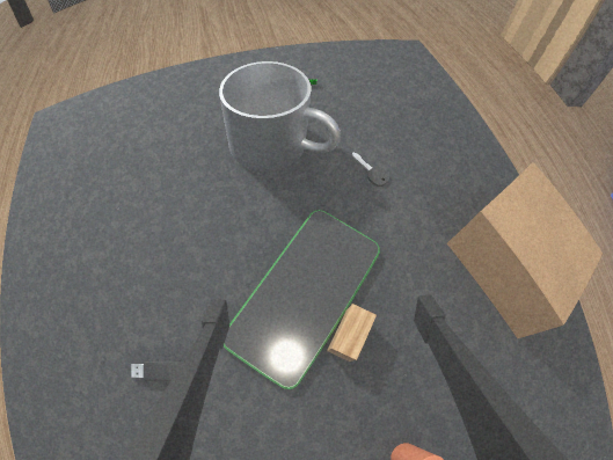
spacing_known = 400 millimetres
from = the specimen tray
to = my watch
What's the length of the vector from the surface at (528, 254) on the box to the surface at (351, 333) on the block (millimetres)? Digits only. 166
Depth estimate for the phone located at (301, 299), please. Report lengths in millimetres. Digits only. 267
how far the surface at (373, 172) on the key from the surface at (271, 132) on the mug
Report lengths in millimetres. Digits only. 119
